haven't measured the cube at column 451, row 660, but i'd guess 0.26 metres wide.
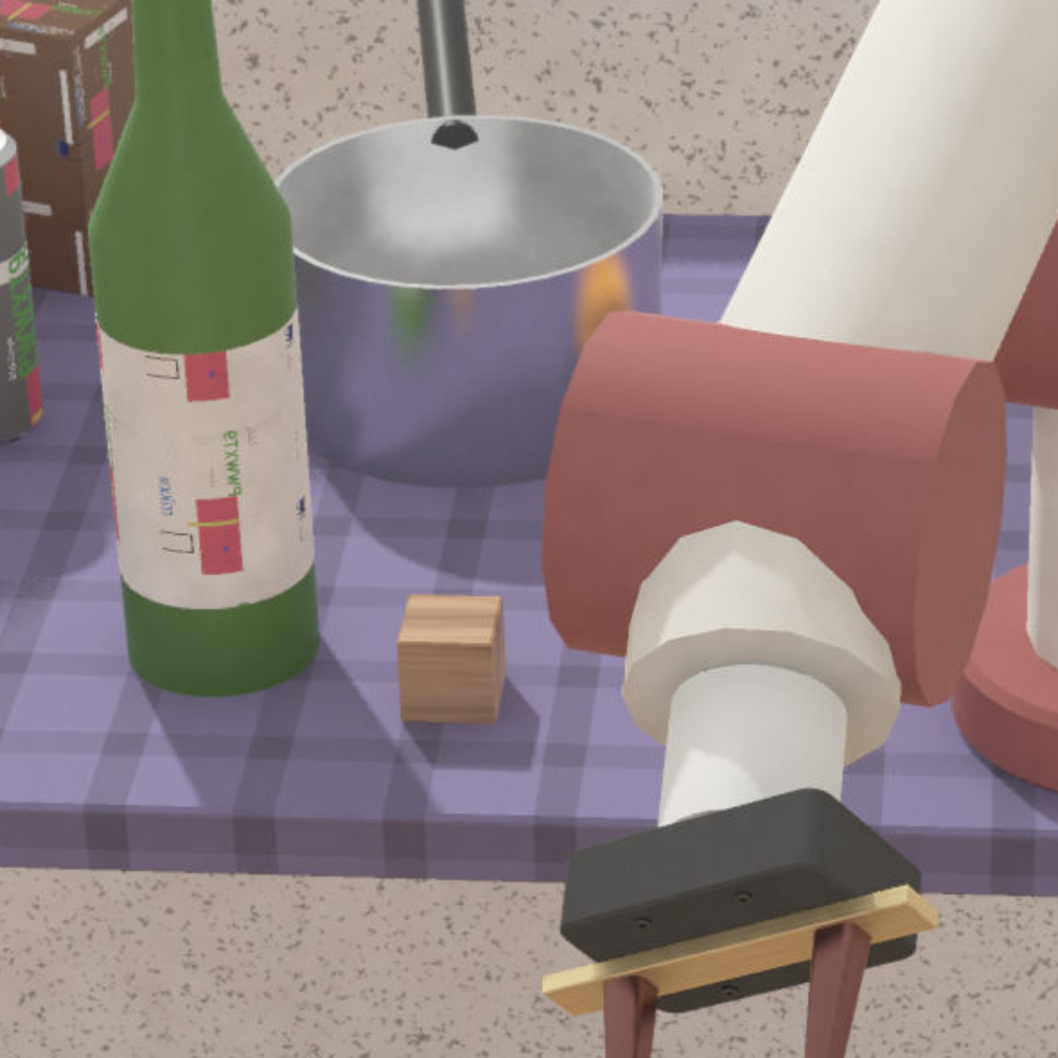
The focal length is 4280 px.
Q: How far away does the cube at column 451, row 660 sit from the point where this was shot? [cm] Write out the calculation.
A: Physical size ≈ 4.0 cm
Opposite edges: (397, 659), (503, 659)
Apparent size = 503 - 397 = 106 px
Depth = focal length · physical size / apparent size = 4280 · 4.0 / 106 = 161.5 cm
